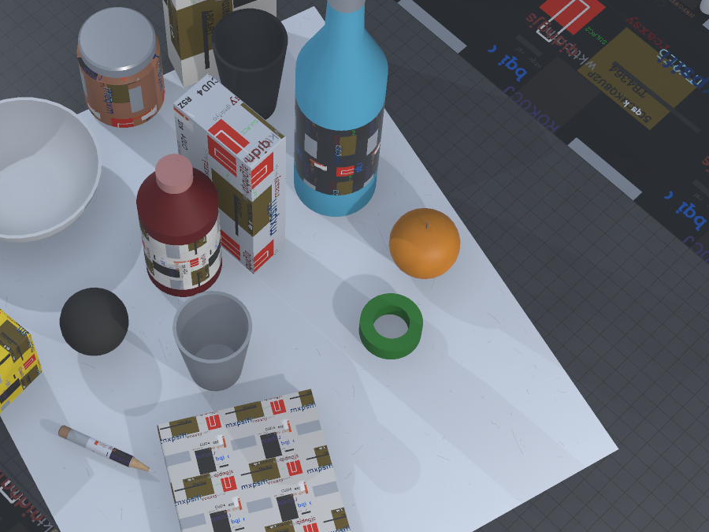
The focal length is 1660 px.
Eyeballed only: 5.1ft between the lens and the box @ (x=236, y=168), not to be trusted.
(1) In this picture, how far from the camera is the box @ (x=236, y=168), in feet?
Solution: 4.4ft
